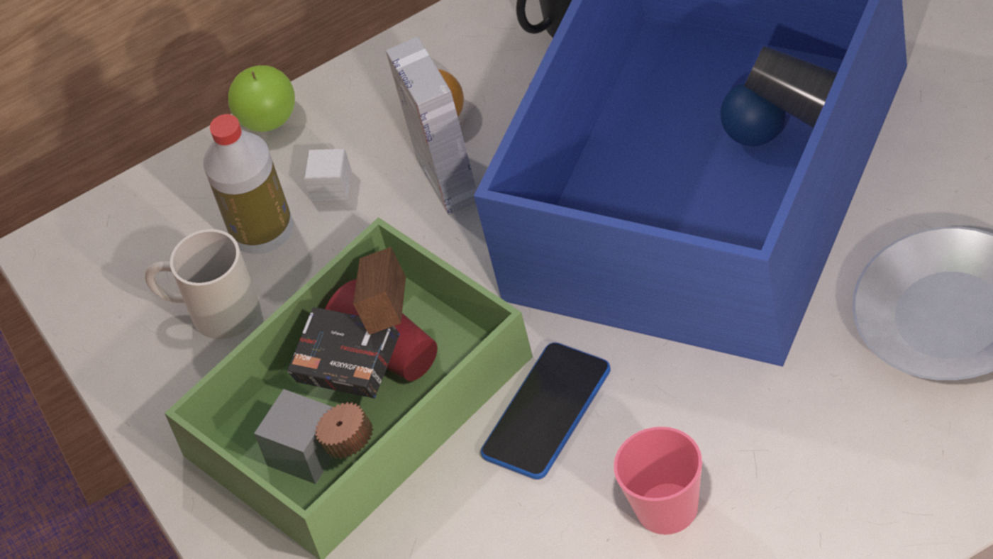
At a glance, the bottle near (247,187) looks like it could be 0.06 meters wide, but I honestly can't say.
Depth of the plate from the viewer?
2.83 meters
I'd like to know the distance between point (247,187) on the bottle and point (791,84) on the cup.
0.56 meters
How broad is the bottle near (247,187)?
0.07 meters
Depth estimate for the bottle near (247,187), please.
2.93 meters
